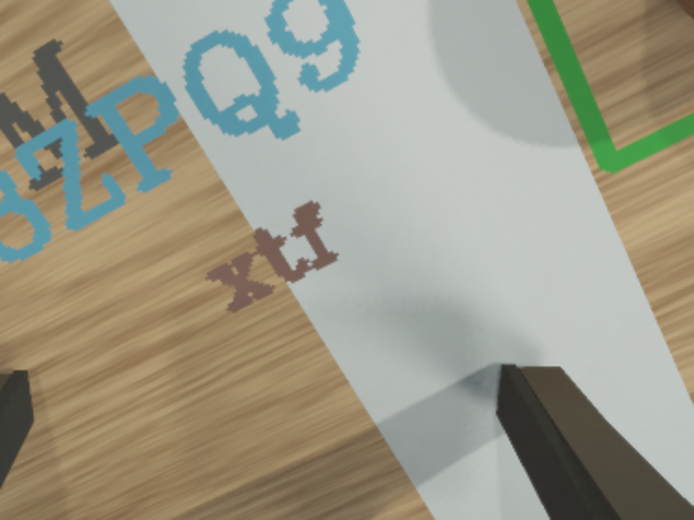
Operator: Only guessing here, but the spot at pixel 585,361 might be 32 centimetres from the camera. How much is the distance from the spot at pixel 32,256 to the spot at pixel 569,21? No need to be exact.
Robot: 8 centimetres
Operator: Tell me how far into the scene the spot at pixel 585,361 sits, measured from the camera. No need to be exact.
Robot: 12 centimetres
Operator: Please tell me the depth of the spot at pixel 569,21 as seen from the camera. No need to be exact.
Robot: 9 centimetres
